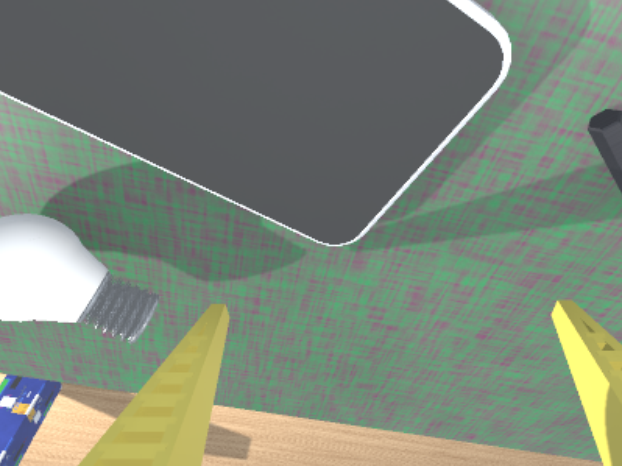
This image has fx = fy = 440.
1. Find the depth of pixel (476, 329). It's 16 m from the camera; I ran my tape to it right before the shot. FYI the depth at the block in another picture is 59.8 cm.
I think there's been a mix-up: it looks like 15.5 cm, not 16 m.
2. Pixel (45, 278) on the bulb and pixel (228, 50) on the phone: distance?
7.8 cm or so.
